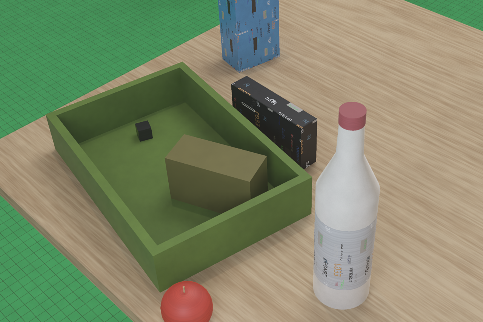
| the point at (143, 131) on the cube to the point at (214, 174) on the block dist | 9.1 in |
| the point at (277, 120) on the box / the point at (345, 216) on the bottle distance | 13.2 in |
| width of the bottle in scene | 2.9 in |
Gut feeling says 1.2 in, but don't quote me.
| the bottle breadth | 2.9 in |
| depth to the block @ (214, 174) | 41 in |
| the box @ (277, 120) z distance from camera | 44.8 in |
